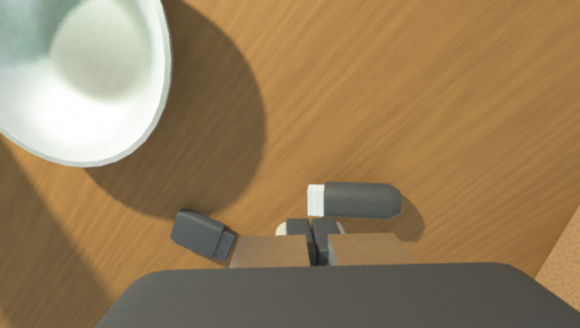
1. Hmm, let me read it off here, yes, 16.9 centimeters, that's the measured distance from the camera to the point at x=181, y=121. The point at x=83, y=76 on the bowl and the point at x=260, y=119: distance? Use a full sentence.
The direct distance between the point at x=83, y=76 on the bowl and the point at x=260, y=119 works out to 10.6 centimeters.
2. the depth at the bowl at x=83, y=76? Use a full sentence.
Seen from the camera, the bowl at x=83, y=76 lies at a depth of 16.5 centimeters.
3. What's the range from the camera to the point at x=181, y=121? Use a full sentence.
The depth of the point at x=181, y=121 is 16.9 centimeters.
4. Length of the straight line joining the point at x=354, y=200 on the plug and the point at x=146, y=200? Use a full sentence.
The vector from the point at x=354, y=200 on the plug to the point at x=146, y=200 has a length of 13.8 centimeters.
